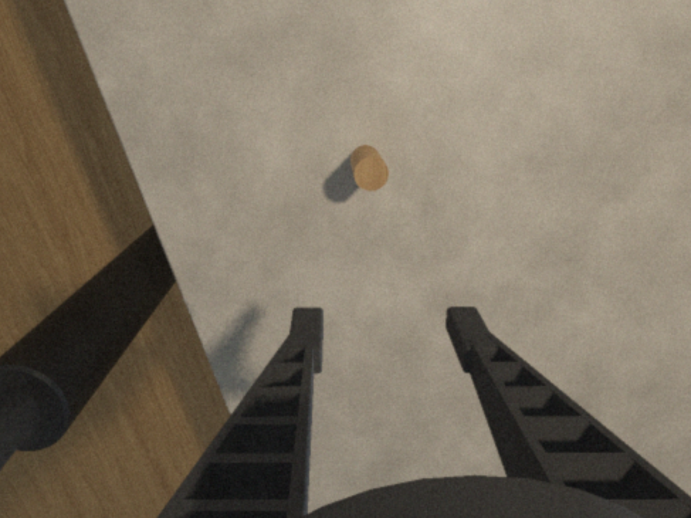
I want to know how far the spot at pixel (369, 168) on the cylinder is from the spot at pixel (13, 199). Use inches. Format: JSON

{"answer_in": 39}

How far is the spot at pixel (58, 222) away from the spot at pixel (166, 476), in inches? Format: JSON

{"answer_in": 26.8}

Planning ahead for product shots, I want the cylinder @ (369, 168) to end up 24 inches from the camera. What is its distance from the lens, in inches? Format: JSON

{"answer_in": 13.4}

